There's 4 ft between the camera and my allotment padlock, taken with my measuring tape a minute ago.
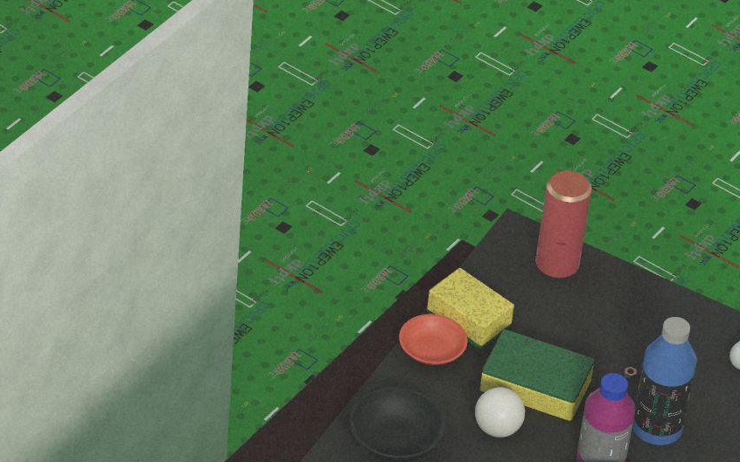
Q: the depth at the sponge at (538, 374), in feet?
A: 13 ft
